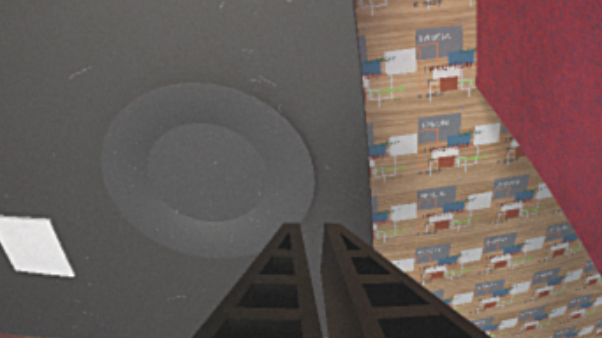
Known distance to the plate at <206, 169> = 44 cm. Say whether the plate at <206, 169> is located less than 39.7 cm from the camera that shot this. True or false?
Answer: False
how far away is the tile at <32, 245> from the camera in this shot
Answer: 51.1 cm.
